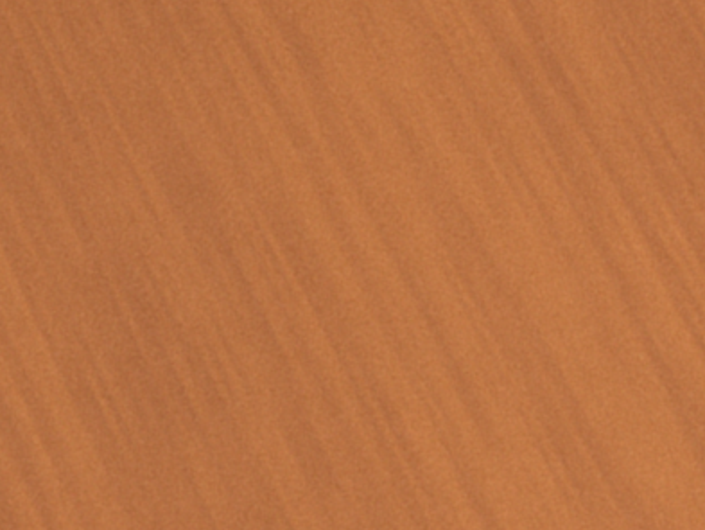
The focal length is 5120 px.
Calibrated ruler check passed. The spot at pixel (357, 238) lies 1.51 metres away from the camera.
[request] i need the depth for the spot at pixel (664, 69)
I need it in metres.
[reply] 1.55
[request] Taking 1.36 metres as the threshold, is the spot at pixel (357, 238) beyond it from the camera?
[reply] yes
